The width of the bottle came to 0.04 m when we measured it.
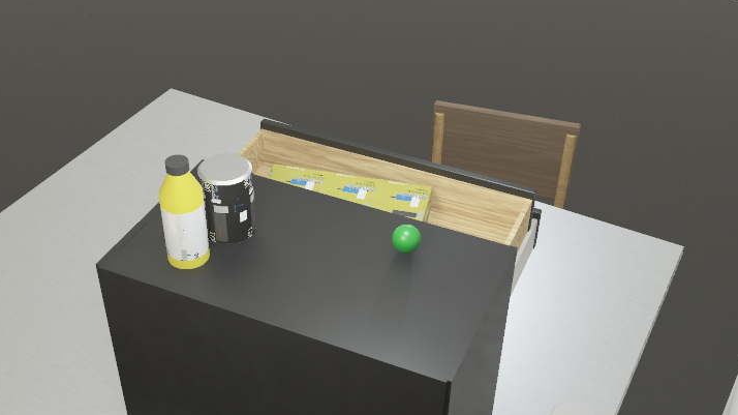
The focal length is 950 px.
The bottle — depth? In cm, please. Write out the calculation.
Actual size = 4.0 cm (as stated)
Opposite edges: (161, 214), (204, 208)
Size in pixels = sqrt((204 - 161)^2 + (214 - 208)^2) = 43 px
Depth = focal length * actual size / size in pixels = 950 * 4.0 / 43 = 88.4 cm
